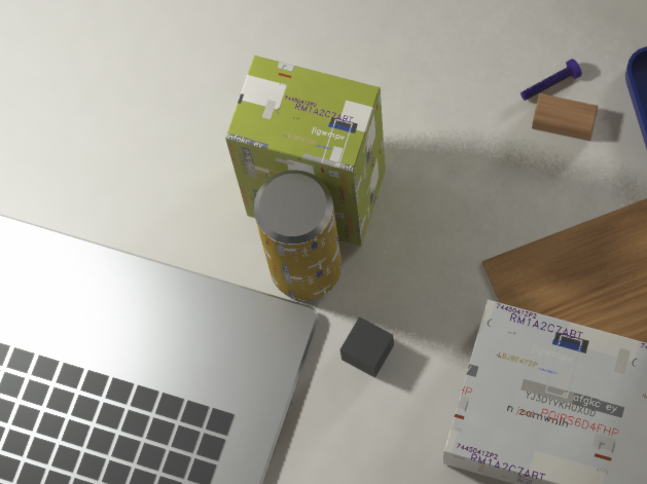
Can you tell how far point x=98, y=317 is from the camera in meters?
1.282 m
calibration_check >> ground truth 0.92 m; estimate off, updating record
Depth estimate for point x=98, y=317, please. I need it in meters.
0.92 m
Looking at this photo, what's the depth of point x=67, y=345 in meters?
0.916 m
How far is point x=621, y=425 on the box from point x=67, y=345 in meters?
0.287 m
